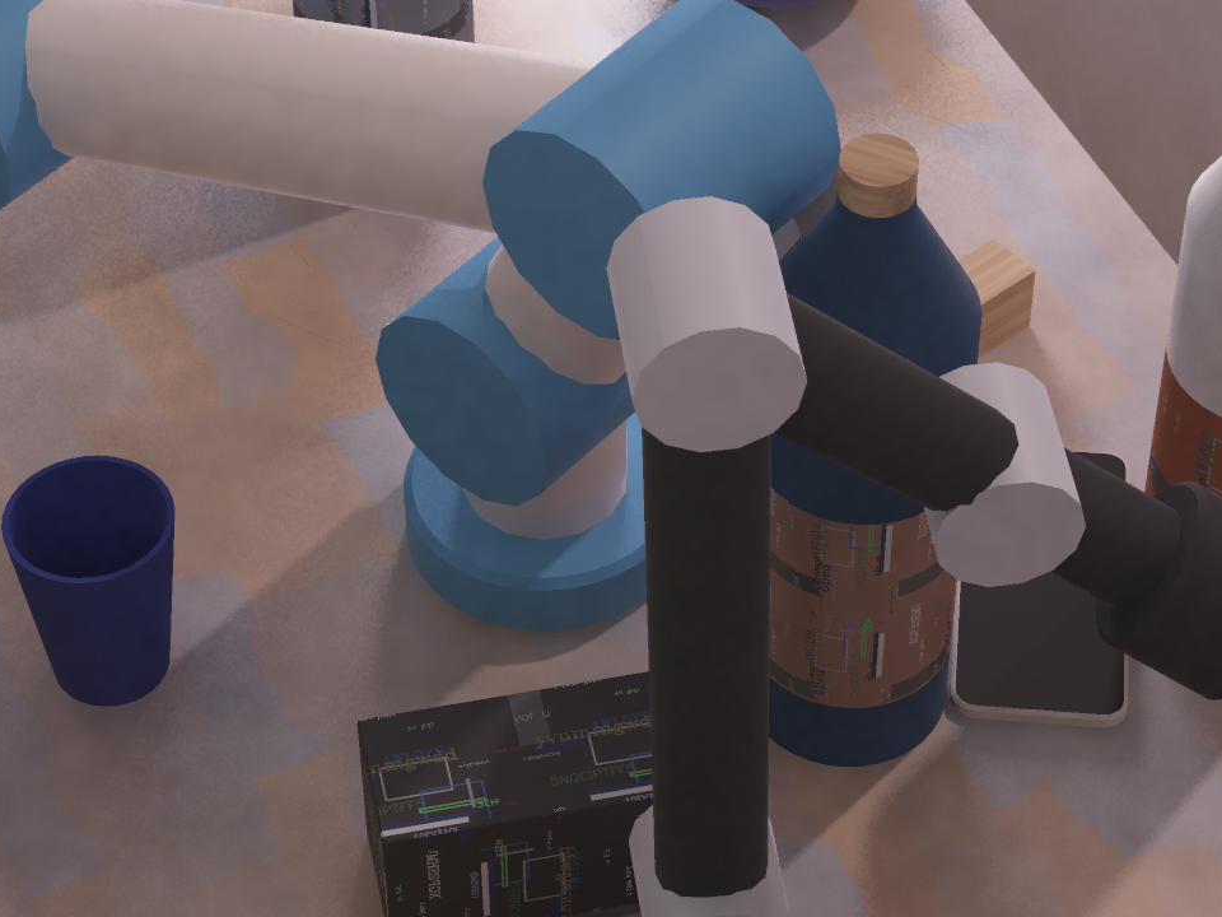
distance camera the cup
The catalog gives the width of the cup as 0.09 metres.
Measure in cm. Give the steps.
Physical size ≈ 9.0 cm (from the question)
Edge pixels: (19, 578), (172, 583)
Size in the image = sqrt((172 - 19)^2 + (583 - 578)^2) = 153 px
Focal length ≈ 3650 px
Depth = focal length * physical size / size in the image = 3650 * 9.0 / 153 = 214.7 cm
